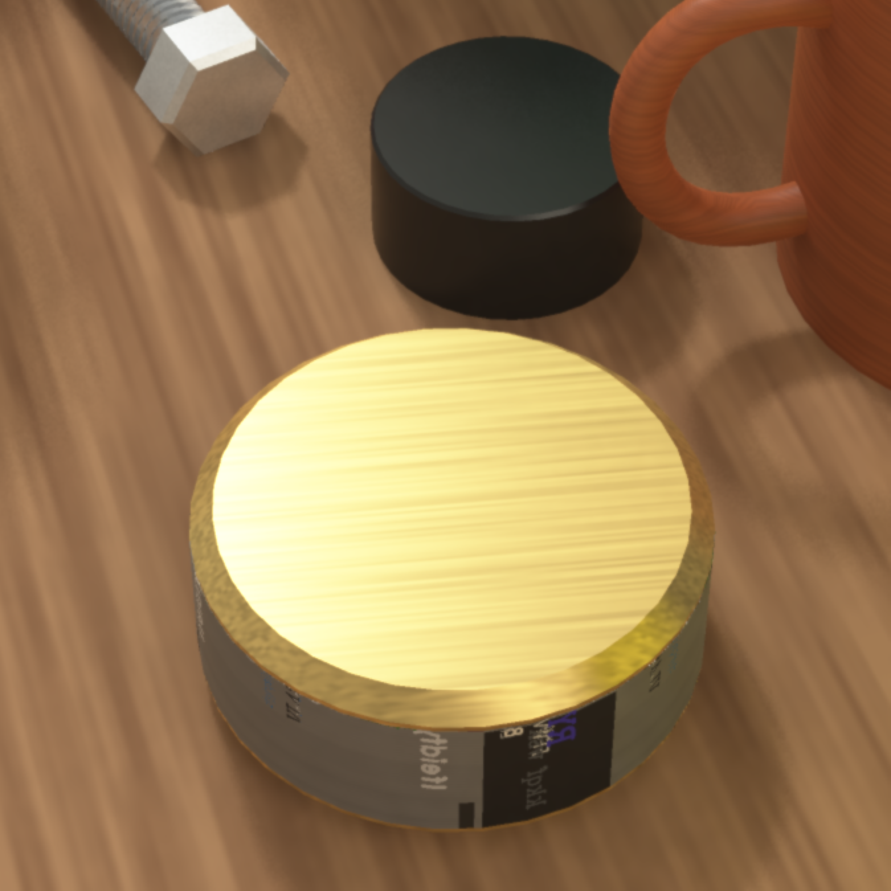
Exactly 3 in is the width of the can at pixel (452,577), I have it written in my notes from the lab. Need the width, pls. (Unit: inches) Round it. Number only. 3
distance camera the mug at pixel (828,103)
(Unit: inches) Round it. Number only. 19
